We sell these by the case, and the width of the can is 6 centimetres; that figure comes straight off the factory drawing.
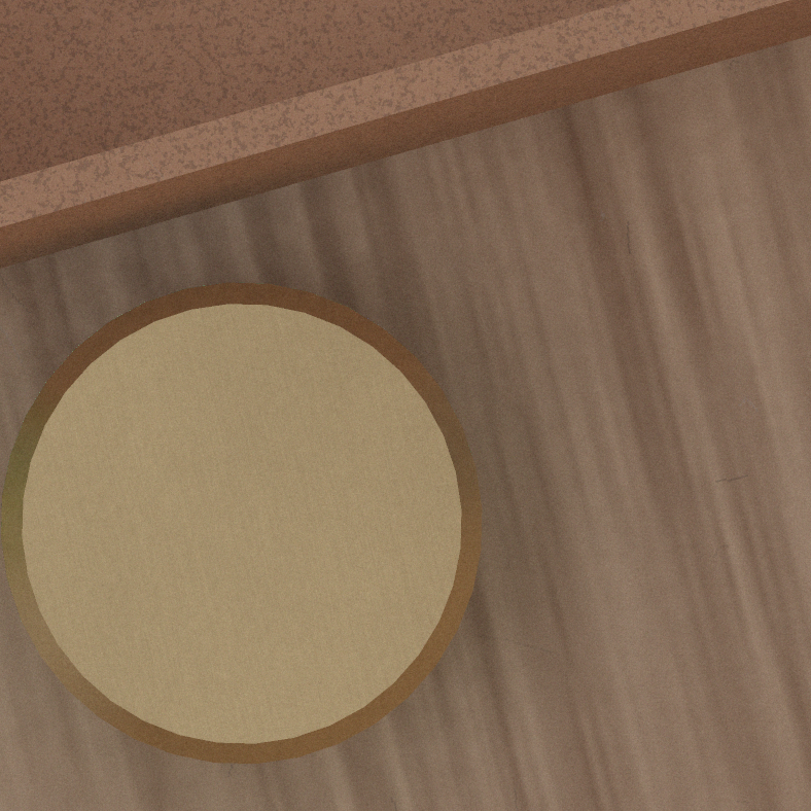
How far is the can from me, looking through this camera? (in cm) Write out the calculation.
Real size ≈ 6.0 cm (from the question)
Opposite edges: (1, 522), (481, 522)
Size in pixels = 481 - 1 = 480 px
Focal length ≈ 2690 px
Distance = focal length × real size / size in pixels = 2690 × 6.0 / 480 = 33.6 cm
